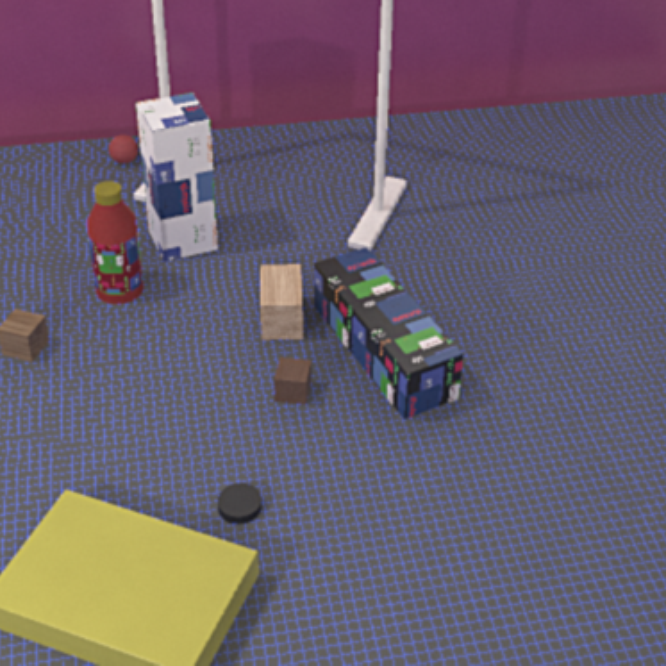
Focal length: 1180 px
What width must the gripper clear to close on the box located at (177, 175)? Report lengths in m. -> 0.079
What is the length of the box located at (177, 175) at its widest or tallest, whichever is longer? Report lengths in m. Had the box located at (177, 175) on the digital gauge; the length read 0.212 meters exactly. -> 0.212
